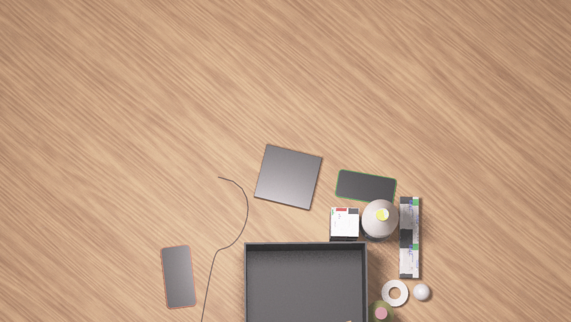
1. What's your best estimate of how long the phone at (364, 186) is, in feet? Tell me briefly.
close to 0.5 ft
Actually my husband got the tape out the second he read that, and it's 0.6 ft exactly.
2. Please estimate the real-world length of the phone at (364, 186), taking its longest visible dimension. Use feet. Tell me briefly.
0.6 ft end to end.
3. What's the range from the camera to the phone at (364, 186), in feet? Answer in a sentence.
It's 21.4 ft away.
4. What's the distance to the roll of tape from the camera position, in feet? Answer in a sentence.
It's 21.2 ft away.
